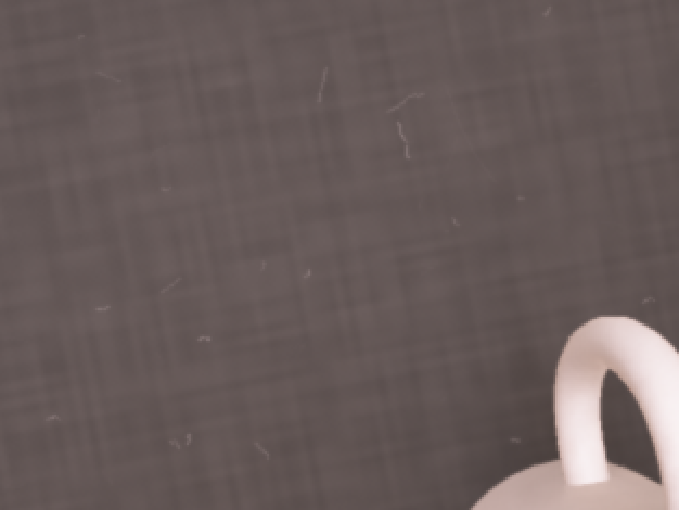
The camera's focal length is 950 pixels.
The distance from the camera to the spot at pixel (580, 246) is 23.9 centimeters.
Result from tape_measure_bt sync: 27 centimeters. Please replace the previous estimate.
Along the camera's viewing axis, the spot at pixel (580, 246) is 27 centimeters out.
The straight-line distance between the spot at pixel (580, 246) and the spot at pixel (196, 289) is 11 centimeters.
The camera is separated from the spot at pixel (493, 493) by 26 centimeters.
